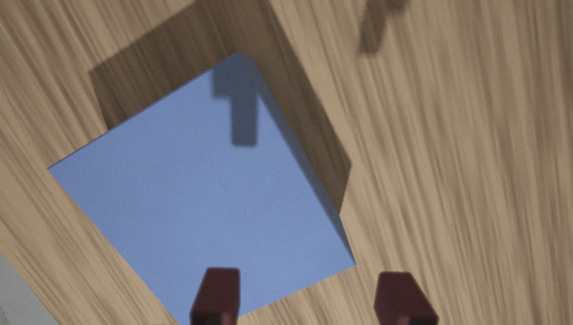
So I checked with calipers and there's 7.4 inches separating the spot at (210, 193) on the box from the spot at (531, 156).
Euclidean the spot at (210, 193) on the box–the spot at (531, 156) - 7.4 inches.
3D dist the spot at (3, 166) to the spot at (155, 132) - 5.3 inches.
